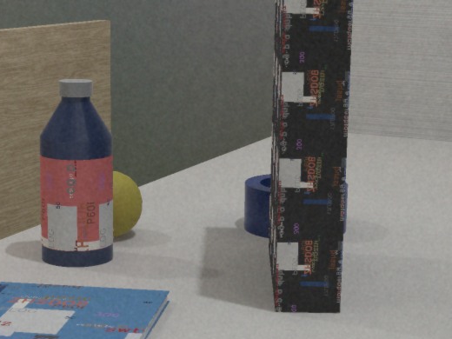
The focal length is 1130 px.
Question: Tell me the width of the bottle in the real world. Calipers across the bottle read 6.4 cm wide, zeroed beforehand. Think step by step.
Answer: Physical size ≈ 6.4 cm (your figure)
So the width is 6.4 cm.
